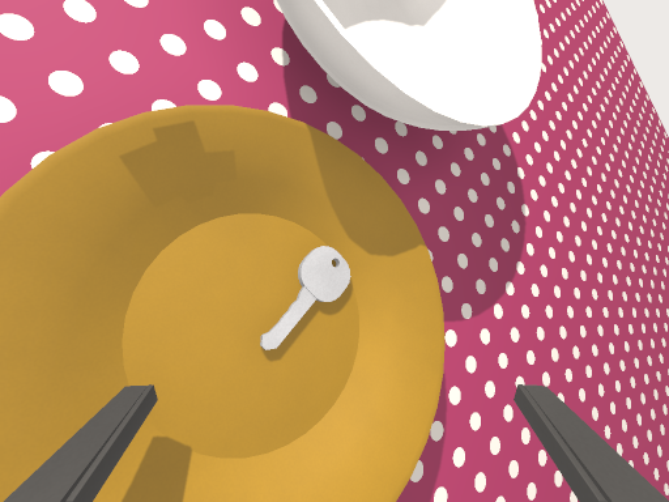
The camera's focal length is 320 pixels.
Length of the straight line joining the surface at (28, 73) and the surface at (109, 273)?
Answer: 7 cm
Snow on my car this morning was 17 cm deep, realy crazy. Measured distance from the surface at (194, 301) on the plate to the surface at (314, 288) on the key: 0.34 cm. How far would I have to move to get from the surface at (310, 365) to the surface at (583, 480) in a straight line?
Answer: 8.7 cm
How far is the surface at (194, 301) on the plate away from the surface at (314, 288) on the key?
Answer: That 0.34 cm doesn't fit this picture. I'd estimate 4.5 cm.
